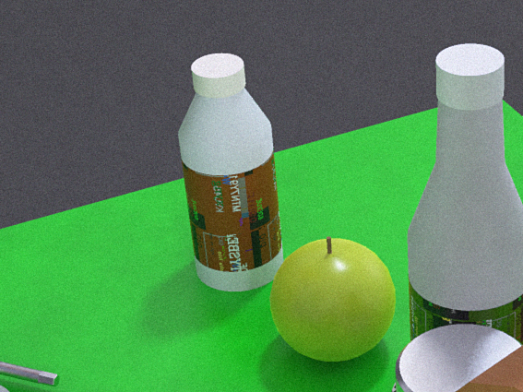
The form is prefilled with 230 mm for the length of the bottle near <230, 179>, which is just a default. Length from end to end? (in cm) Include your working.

Distance from the camera ~ 85.3 cm
Endpoints: (214, 53), (245, 289)
Apparent span = sqrt((245 - 214)**2 + (289 - 53)**2) = 238 px
Focal length ~ 1430 px
Physical span = distance from the camera * apparent span / focal length = 85.3 * 238 / 1430 = 14.2 cm
